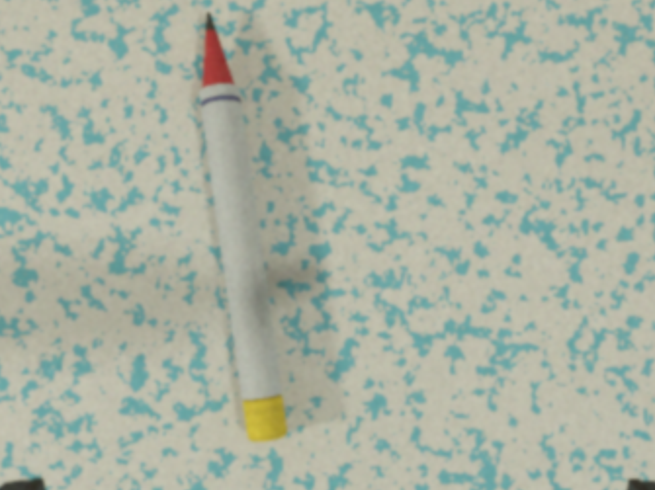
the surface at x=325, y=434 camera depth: 234 millimetres.
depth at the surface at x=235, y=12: 247 millimetres.
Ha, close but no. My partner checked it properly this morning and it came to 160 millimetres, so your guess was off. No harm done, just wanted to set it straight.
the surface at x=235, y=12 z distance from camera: 160 millimetres.
